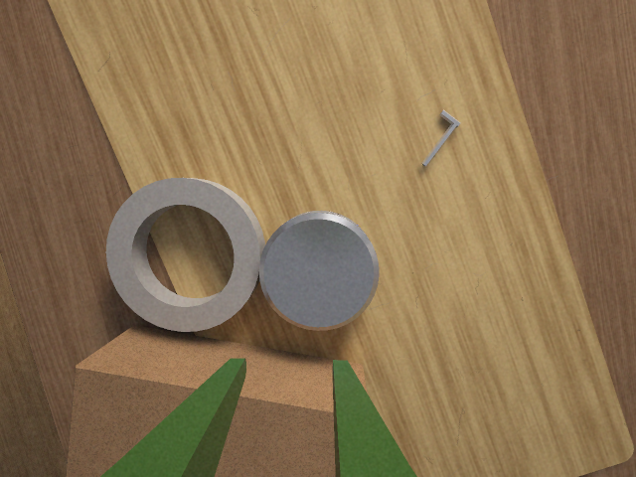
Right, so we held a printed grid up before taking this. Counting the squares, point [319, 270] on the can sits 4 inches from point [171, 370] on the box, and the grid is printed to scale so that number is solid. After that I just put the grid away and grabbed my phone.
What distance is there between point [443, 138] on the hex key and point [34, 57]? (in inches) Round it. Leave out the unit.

11

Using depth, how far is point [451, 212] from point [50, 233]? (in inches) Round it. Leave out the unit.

11

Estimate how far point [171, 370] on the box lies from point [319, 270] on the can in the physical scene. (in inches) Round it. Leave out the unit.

4

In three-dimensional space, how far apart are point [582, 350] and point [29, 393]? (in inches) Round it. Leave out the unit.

55

